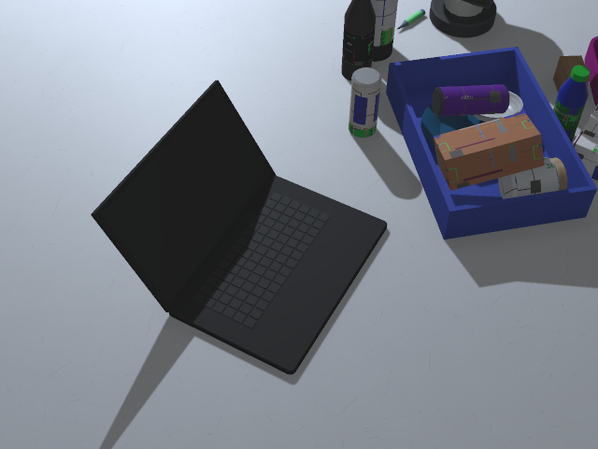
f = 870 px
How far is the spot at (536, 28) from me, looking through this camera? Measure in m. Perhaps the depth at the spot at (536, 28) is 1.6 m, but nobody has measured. 1.85 m.
